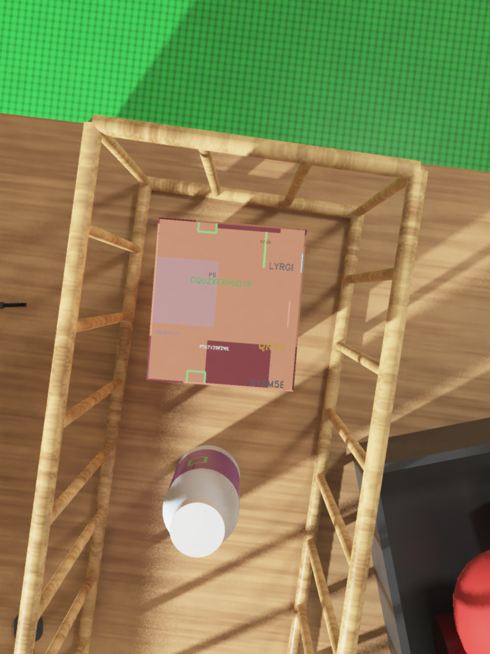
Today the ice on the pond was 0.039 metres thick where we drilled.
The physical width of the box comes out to 0.062 metres.
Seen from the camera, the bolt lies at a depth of 0.57 metres.
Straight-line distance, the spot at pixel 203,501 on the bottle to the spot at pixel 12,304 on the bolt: 0.21 metres.
